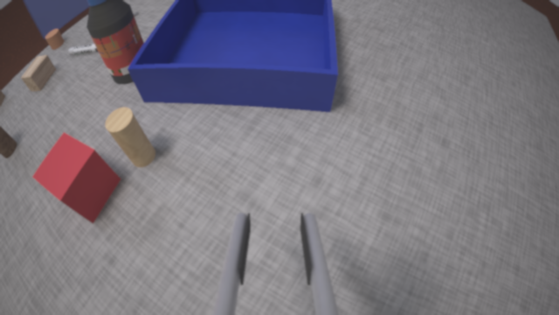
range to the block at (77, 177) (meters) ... 0.18
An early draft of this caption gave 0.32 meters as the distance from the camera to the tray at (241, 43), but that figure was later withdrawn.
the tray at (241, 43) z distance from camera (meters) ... 0.33
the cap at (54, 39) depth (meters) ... 0.35
